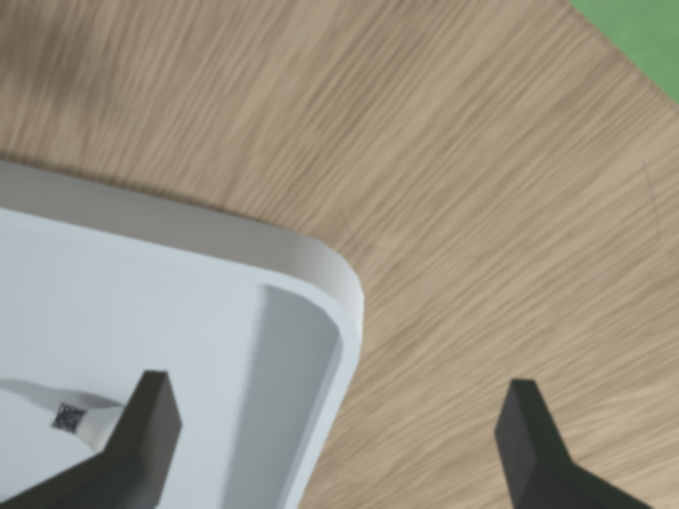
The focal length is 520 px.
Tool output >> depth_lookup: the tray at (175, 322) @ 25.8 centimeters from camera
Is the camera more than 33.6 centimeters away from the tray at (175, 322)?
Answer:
No
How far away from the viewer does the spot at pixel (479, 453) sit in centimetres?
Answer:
31.8
